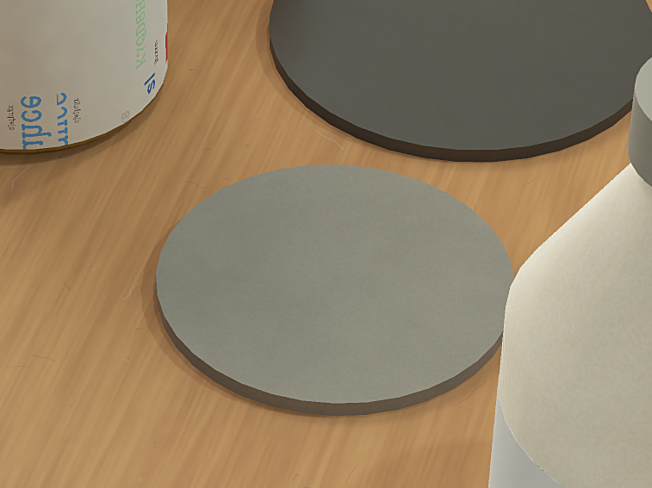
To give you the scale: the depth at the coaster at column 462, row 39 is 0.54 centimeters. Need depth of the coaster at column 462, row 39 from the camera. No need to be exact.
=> Roughly 81 centimeters. The 0.54 centimeters figure must have the wrong number or unit.
